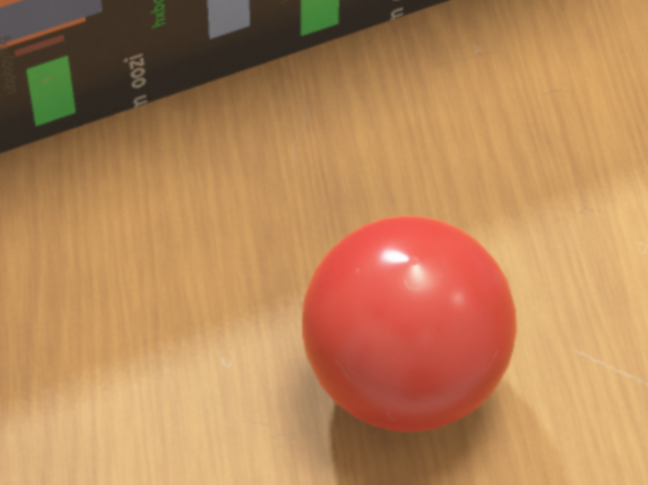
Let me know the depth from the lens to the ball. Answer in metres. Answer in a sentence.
The camera sees the ball at a depth of 0.369 m.
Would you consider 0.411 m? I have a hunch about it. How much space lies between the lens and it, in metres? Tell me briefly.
The camera is separated from the ball by 0.369 m.
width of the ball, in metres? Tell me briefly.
The width of the ball is 0.042 m.
